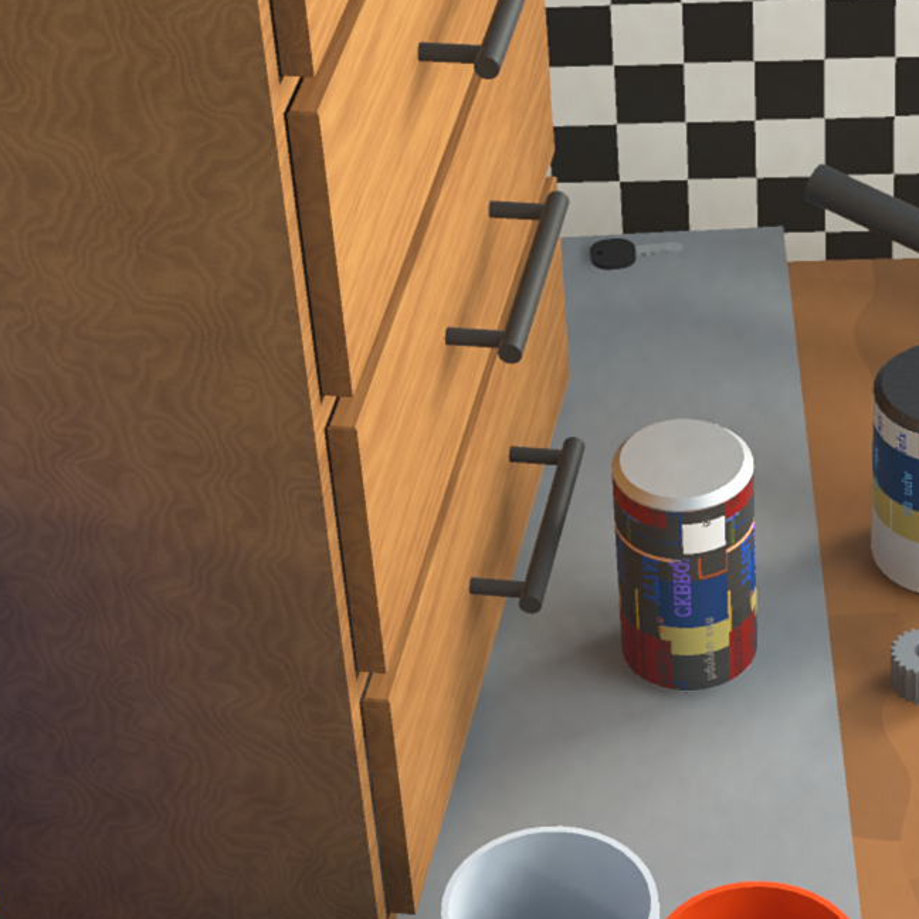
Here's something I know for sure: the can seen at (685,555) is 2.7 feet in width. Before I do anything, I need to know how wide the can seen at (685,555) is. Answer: That 2.7 feet doesn't fit this picture. I'd estimate 0.2 feet.
